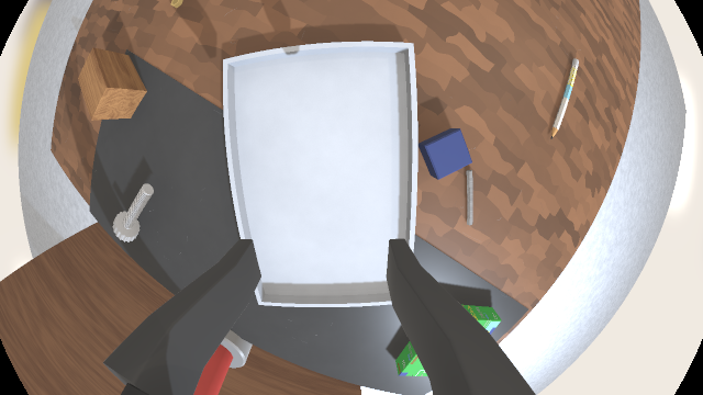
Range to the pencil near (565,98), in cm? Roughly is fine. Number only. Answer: 18
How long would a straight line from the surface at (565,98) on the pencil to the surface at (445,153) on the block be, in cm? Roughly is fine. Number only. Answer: 19
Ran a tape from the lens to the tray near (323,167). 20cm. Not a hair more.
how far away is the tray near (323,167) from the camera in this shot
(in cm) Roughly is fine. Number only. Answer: 20
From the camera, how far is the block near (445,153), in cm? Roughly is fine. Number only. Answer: 18
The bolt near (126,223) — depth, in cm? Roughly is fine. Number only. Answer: 19
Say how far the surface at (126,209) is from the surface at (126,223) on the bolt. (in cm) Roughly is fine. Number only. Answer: 4
